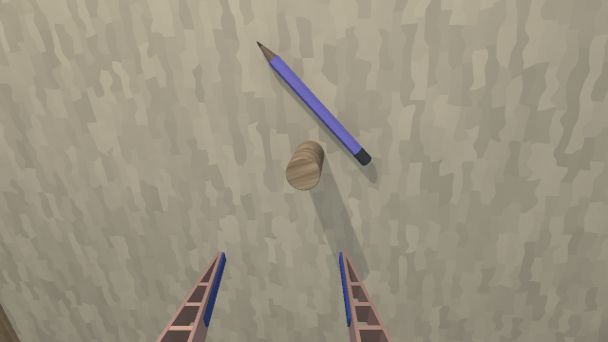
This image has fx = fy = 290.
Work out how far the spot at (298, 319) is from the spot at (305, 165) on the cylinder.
about 21.6 cm

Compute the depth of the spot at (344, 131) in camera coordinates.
about 25.3 cm

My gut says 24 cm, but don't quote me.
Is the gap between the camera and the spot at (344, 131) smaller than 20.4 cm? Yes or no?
no

